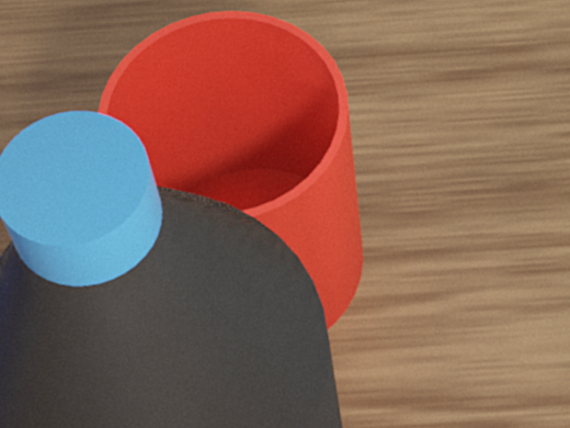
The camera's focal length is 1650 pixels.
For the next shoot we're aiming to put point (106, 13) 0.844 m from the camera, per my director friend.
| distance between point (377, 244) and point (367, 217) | 0.013 m. |
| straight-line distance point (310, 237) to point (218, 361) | 0.231 m. |
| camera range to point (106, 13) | 0.727 m. |
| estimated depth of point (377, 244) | 0.657 m. |
